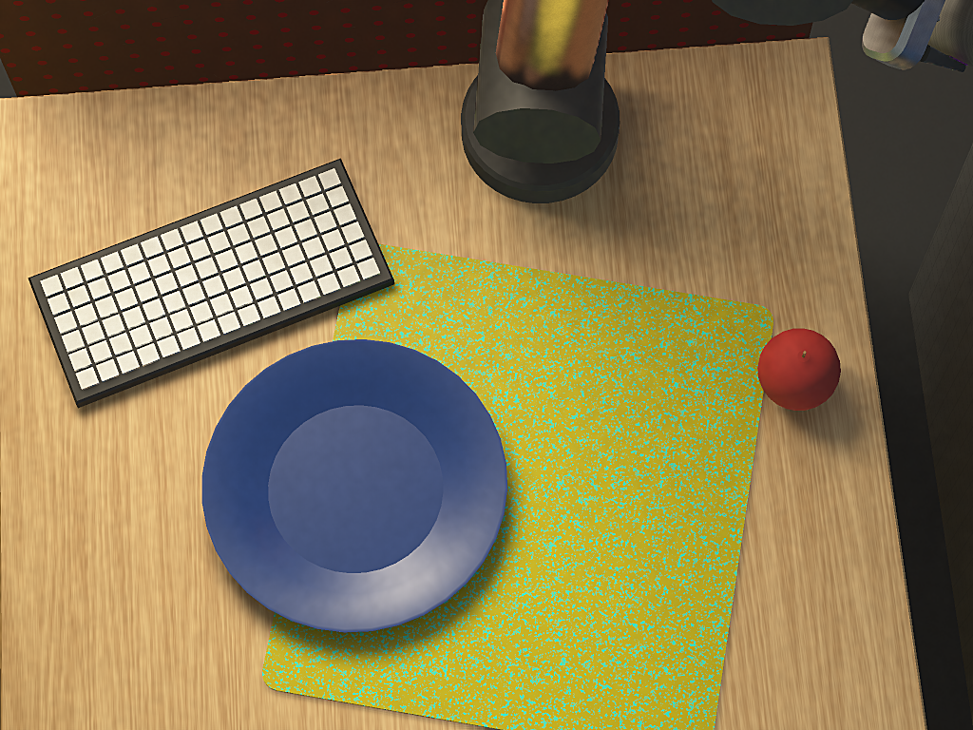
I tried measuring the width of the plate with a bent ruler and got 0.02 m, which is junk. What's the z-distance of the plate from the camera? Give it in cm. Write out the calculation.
Physical size ≈ 26.3 cm
Edge pixels: (201, 485), (506, 485)
Size in the image = 506 - 201 = 305 px
Focal length ≈ 2370 px
Depth = focal length · physical size / size in the image = 2370 · 26.3 / 305 = 204.4 cm
